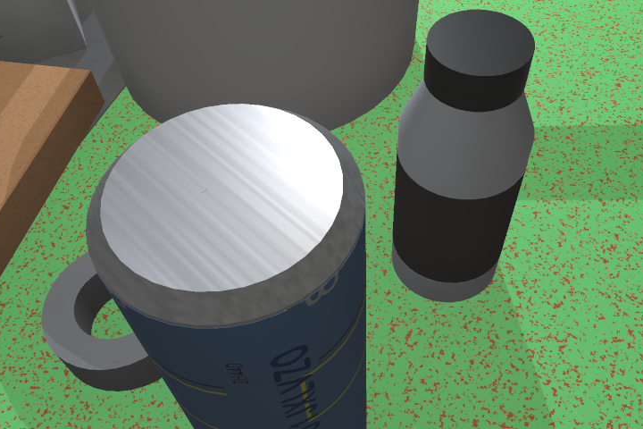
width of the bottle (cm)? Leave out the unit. 4.1
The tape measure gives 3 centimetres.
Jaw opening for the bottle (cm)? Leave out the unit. 3
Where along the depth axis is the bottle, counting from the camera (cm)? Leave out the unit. 13.8
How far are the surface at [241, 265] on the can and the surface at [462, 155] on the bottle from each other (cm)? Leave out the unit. 7.5
